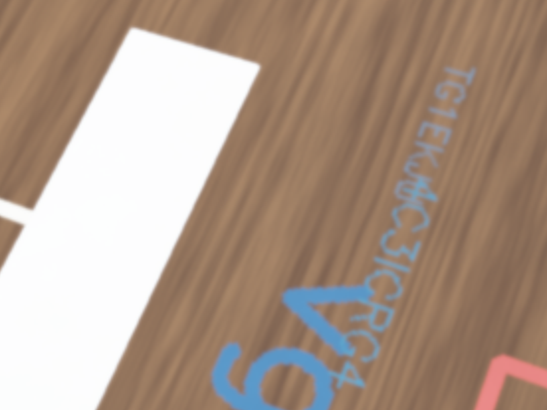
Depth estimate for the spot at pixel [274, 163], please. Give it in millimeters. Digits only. 244
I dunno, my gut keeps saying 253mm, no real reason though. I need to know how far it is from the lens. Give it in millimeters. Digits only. 244
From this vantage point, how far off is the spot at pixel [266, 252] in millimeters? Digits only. 233
